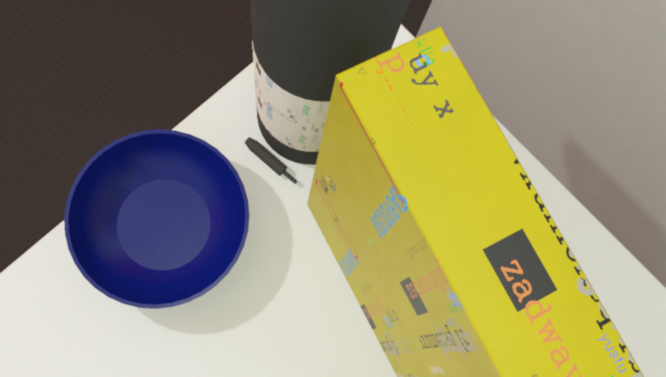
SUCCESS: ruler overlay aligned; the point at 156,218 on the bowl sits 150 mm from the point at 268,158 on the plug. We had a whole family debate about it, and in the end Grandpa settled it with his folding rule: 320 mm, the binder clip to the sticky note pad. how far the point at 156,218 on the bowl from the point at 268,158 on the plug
150 mm
